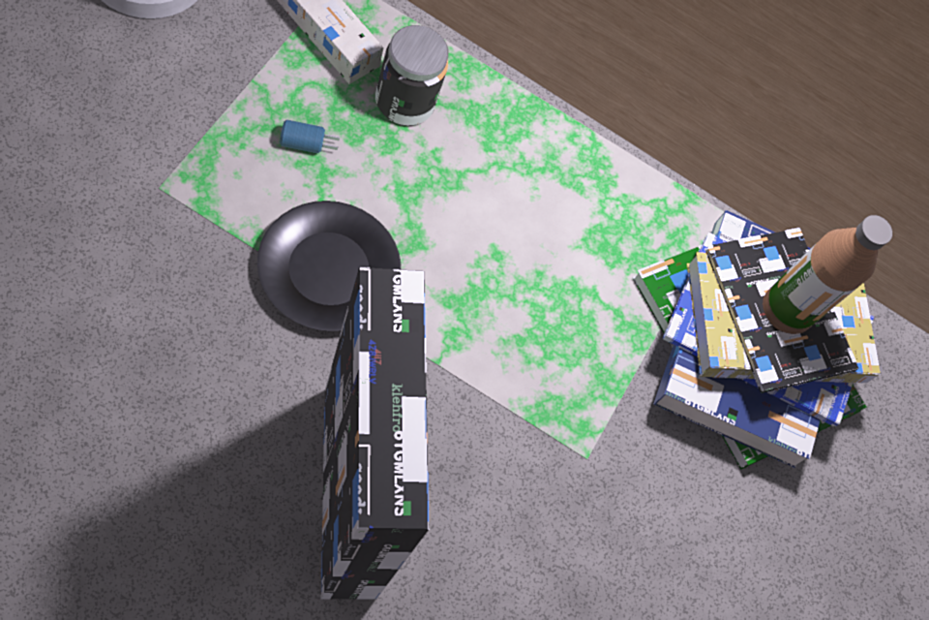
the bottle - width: 57 millimeters
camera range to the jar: 1297 millimeters
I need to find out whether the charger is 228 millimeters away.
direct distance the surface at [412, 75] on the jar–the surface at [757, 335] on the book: 466 millimeters
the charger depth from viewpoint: 1330 millimeters
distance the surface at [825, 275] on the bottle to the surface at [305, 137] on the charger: 582 millimeters
